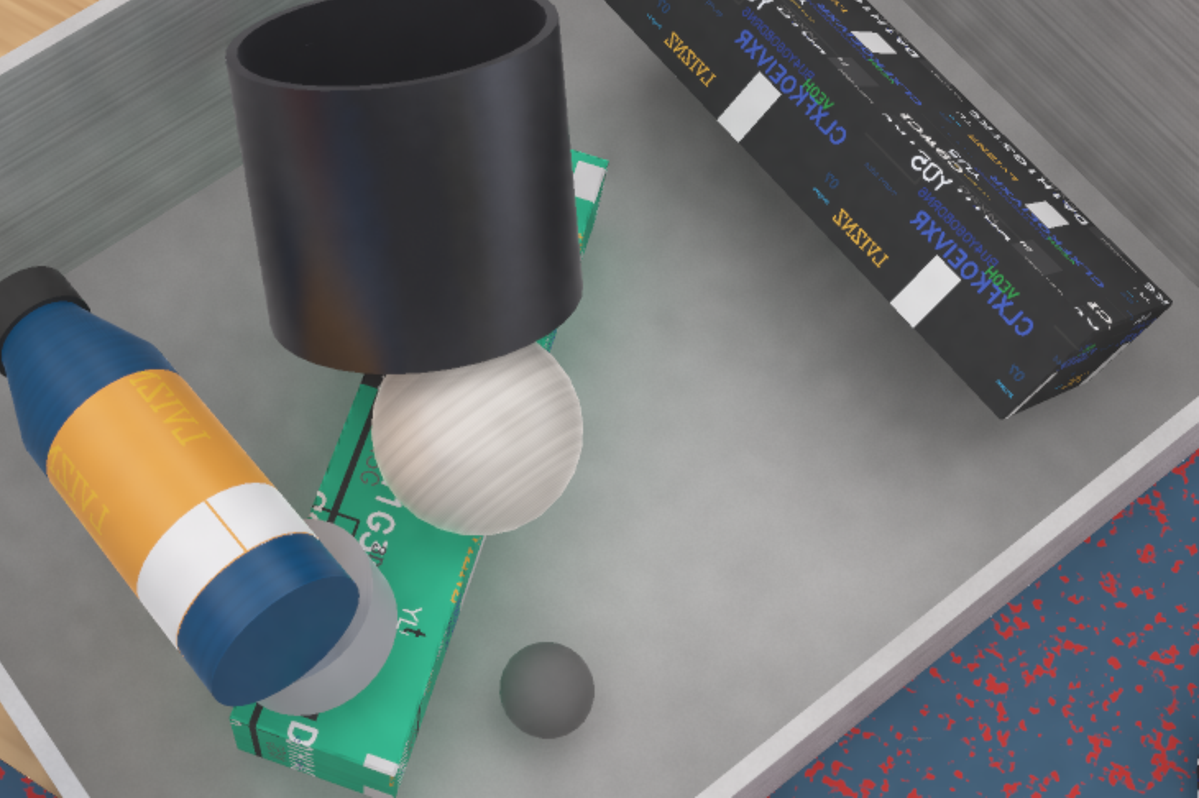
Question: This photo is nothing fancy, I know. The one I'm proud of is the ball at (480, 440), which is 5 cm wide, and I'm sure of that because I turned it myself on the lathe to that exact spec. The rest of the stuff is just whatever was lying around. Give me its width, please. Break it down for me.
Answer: Actual size ~ 5.0 cm (as stated)
No estimate is needed, so the answer is 5.0 cm.
